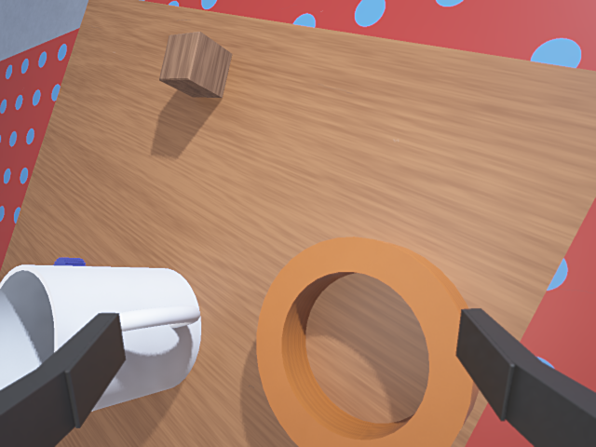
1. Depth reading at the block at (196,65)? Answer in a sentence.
The range from the camera to the block at (196,65) is 26 cm.
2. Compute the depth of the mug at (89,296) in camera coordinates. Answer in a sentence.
Along the camera's viewing axis, the mug at (89,296) is 21.6 cm out.
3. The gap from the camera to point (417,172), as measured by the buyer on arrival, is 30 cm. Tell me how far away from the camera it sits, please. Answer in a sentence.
The z-distance from the camera to point (417,172) is 30 cm.
